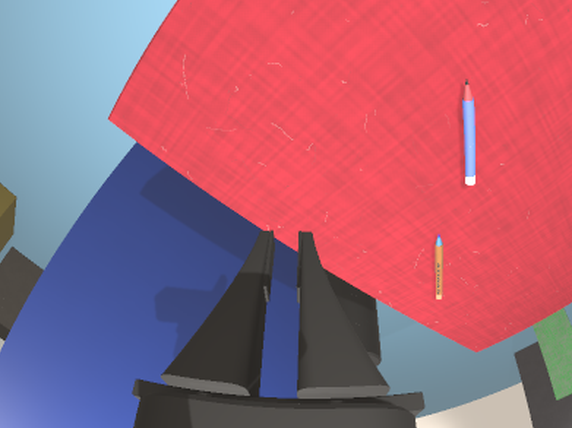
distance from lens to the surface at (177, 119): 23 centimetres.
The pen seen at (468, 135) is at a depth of 20 centimetres.
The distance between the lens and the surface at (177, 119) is 23 centimetres.
